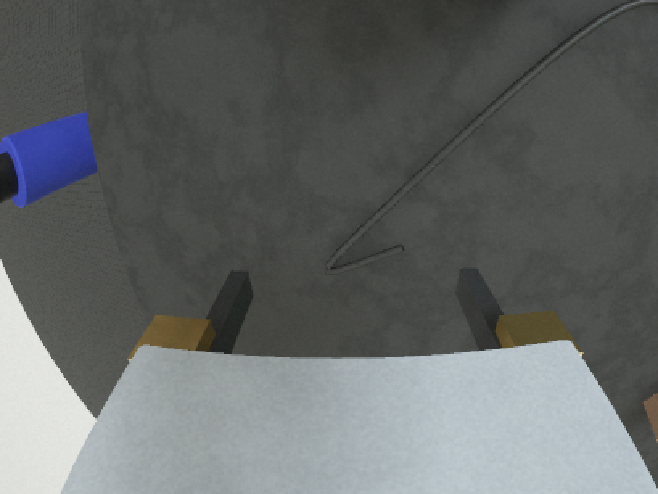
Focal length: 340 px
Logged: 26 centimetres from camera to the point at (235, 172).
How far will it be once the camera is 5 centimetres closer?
21 centimetres.
